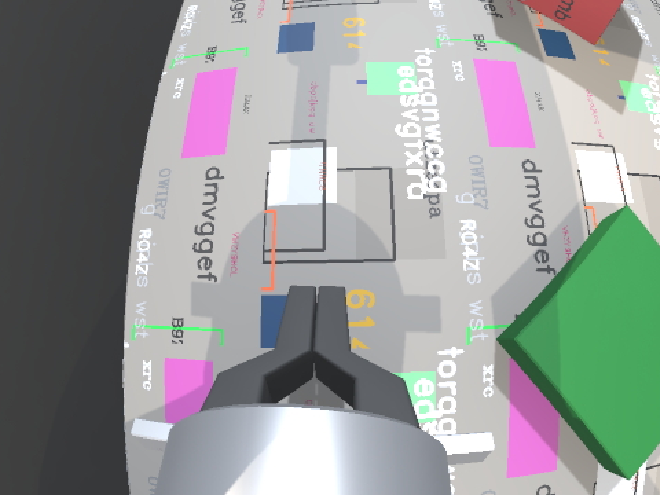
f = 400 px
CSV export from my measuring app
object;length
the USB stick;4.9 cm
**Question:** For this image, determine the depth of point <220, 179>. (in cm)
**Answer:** around 18.6cm

